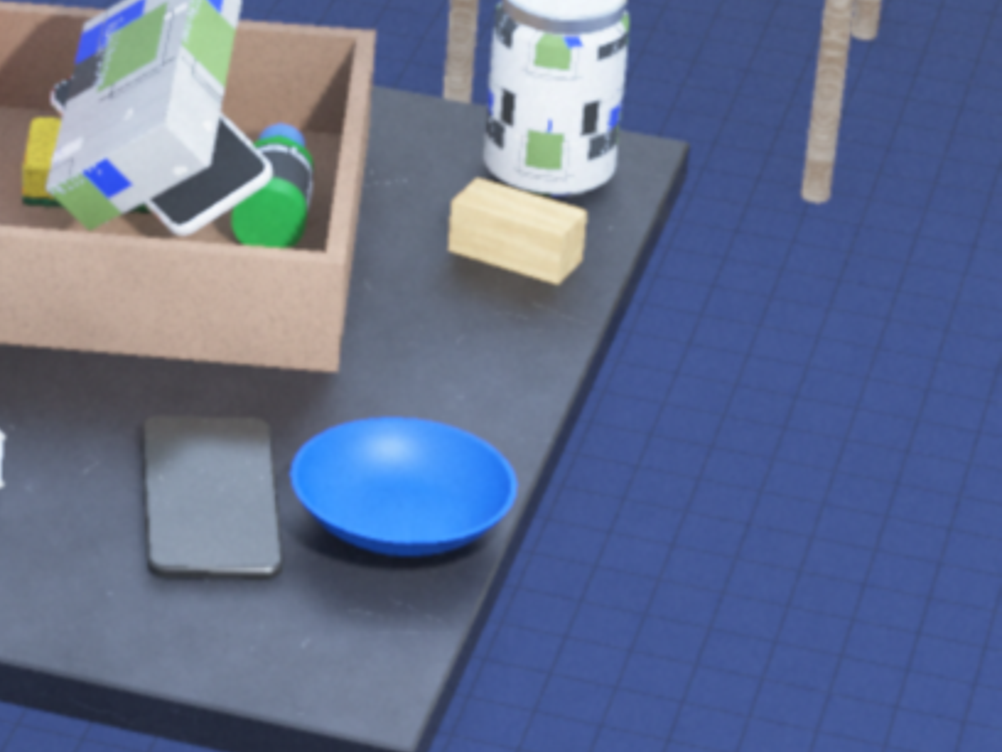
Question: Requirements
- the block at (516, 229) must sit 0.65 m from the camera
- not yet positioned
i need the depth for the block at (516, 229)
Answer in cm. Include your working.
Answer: Real size ≈ 8.3 cm
Edge pixels: (452, 211), (580, 249)
Apparent size = sqrt((580 - 452)^2 + (249 - 211)^2) = 134 px
Focal length ≈ 4400 px
Distance from the camera = focal length * real size / apparent size = 4400 * 8.3 / 134 = 272.5 cm
